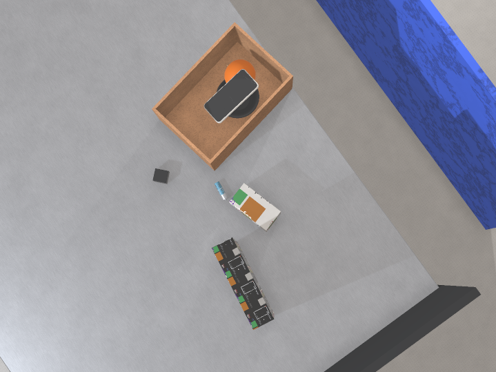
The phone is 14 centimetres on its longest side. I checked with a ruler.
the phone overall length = 14 centimetres
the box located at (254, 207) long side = 12 centimetres
